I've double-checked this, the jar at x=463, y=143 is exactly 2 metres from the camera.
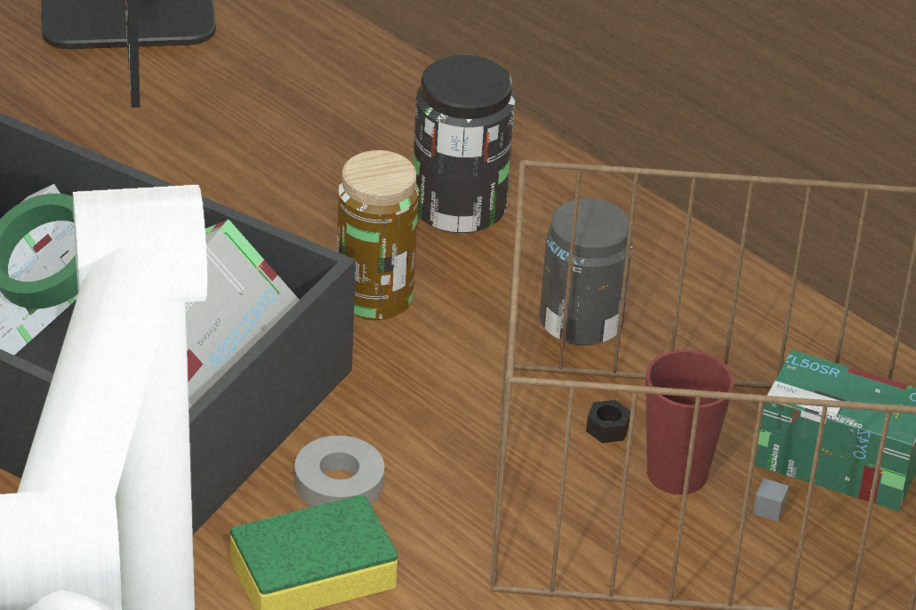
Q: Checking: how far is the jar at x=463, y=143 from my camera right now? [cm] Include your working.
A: Depth = 200.0 cm (given)
There's nothing to calculate: the depth is 200.0 cm.
